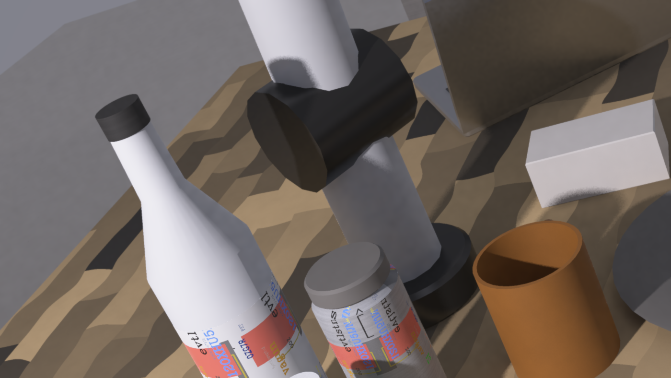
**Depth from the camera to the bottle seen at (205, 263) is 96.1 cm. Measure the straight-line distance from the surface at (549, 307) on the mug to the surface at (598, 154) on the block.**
34.4 cm.

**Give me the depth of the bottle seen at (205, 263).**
96.1 cm.

